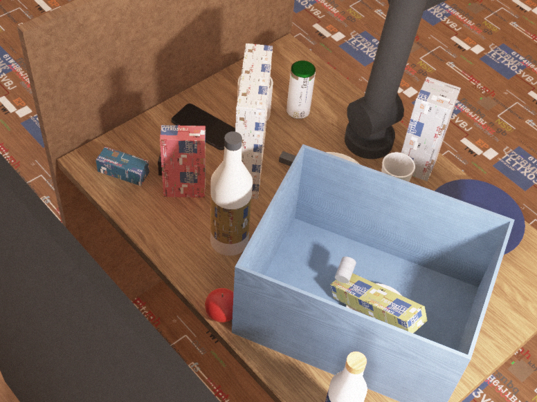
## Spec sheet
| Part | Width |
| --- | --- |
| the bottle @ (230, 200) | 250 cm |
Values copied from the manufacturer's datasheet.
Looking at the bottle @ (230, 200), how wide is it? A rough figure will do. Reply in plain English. Roughly 7 cm. The 250 cm figure must have the wrong number or unit.
